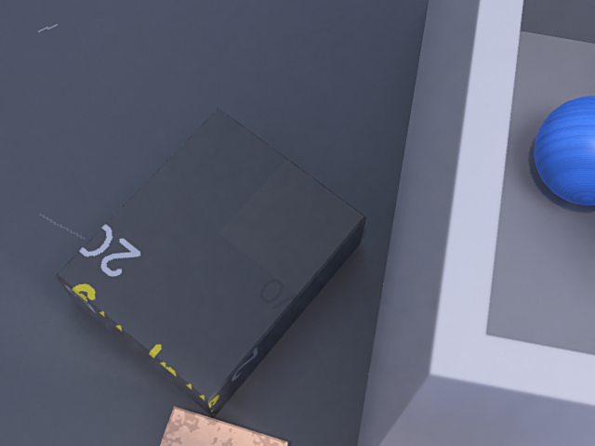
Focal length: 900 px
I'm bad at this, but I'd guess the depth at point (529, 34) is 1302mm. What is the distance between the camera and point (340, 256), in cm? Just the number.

32.1

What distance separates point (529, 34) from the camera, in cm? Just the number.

37.2

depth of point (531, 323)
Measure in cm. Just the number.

32.6

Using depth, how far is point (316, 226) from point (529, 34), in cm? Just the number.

13.3

